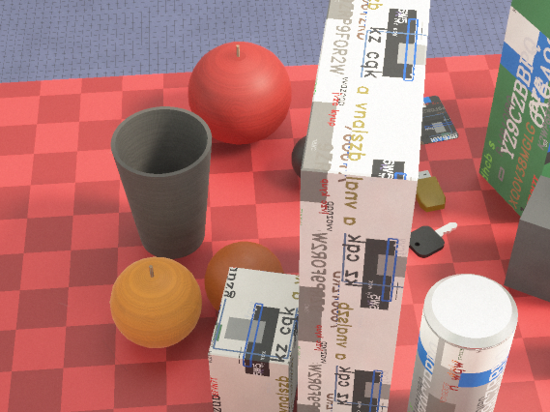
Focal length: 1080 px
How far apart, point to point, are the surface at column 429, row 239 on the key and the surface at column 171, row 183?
Just about 0.208 metres.

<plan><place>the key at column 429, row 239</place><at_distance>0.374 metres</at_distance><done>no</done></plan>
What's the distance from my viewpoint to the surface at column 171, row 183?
Somewhere near 0.736 metres.

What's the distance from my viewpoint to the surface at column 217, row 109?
0.841 metres from the camera.

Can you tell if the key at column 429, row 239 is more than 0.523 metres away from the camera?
Yes.

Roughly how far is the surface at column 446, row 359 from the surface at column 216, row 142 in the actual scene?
roughly 0.348 metres

